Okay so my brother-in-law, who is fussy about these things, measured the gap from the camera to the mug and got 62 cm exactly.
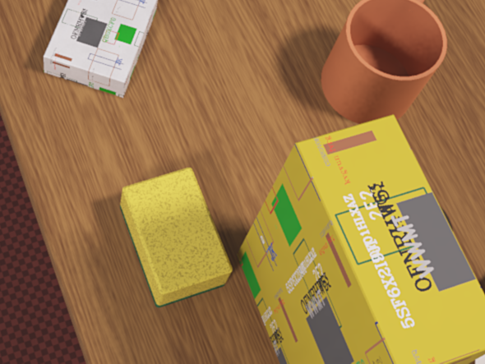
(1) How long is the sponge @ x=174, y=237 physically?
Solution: 7 cm
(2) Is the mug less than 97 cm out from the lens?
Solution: yep
